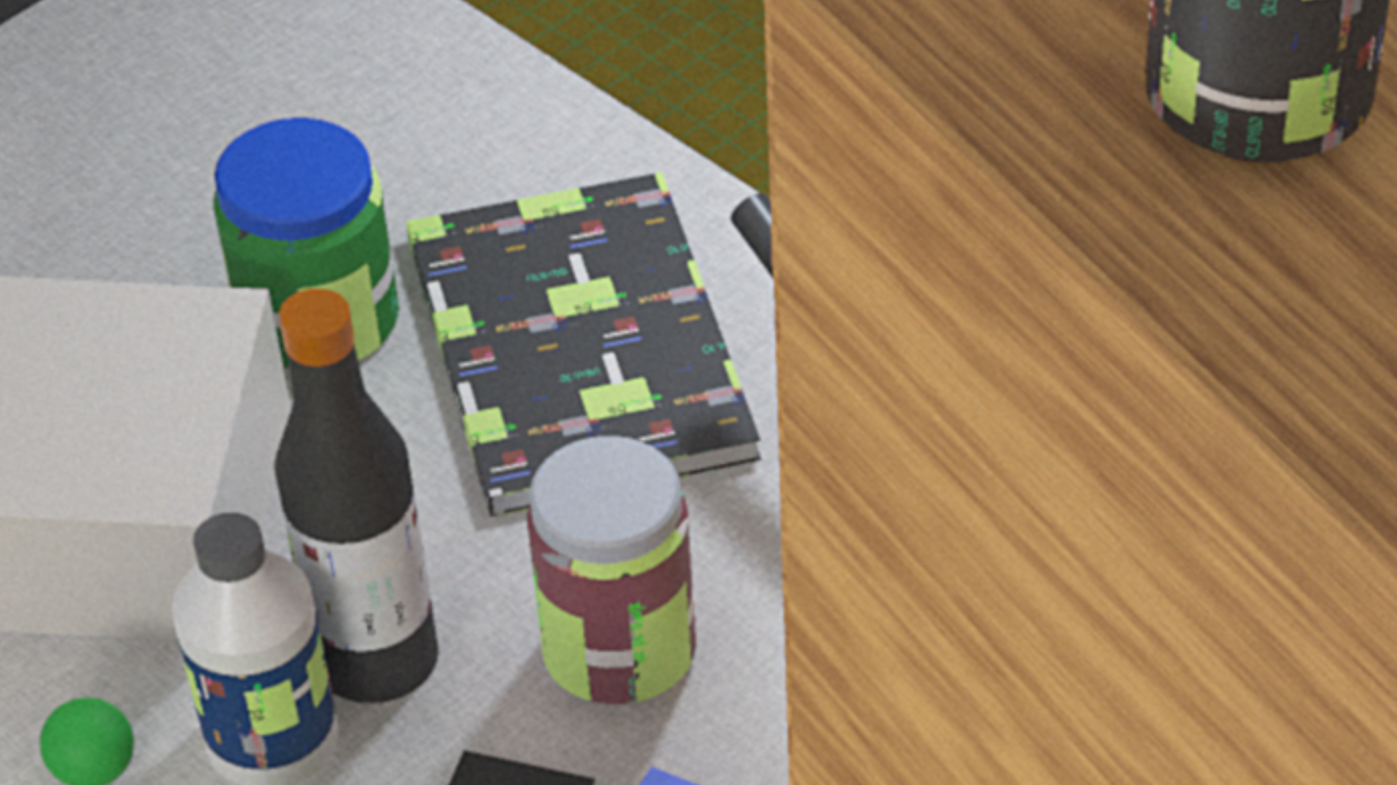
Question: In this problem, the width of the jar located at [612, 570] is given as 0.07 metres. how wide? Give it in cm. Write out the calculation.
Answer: True size = 7.0 cm (your figure)
There's nothing to calculate: the width is 7.0 cm.
